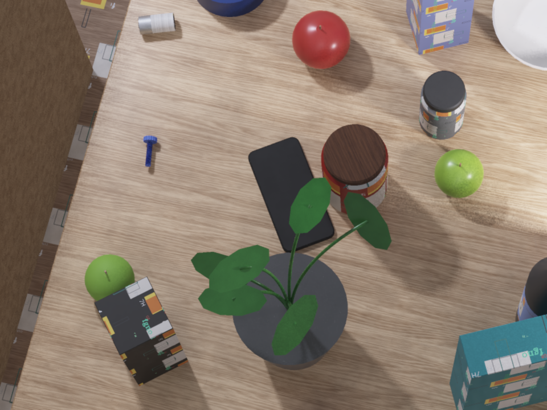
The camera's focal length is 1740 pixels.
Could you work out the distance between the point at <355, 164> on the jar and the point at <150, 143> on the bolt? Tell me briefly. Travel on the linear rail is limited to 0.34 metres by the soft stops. About 0.32 metres.
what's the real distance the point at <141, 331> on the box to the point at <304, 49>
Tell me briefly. It's about 0.49 metres.
